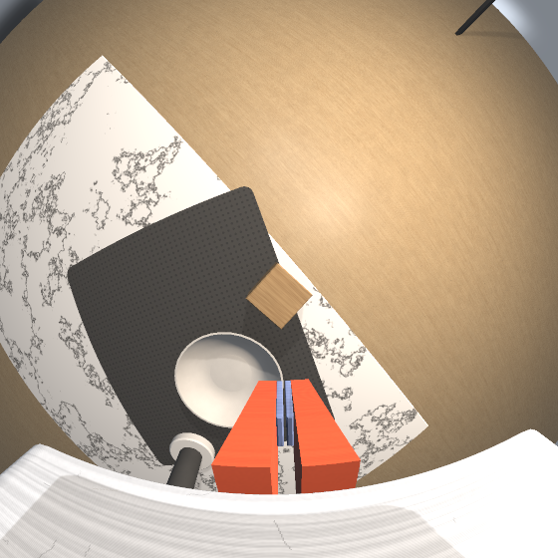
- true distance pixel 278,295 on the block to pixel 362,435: 13.8 inches
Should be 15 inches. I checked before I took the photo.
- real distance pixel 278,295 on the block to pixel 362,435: 15 inches
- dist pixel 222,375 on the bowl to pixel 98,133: 21.8 inches
